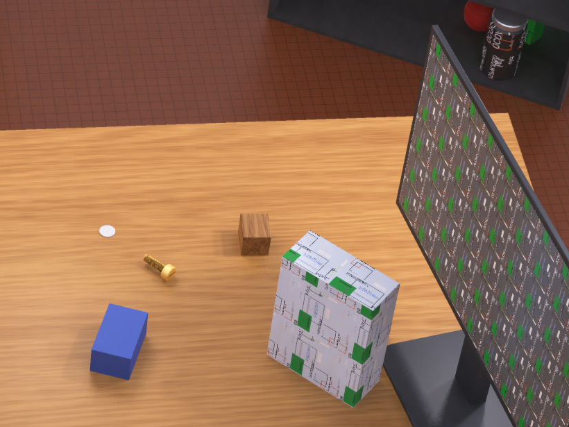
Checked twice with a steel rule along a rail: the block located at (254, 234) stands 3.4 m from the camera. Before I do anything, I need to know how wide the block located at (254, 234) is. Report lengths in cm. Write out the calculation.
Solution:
Depth = 340.0 cm (your figure)
Endpoints: (239, 234), (270, 234)
Apparent size = 270 − 239 = 31 px
Focal length ≈ 2300 px
Physical size = depth × apparent size ÷ focal length = 340.0 × 31 ÷ 2300 = 4.6 cm
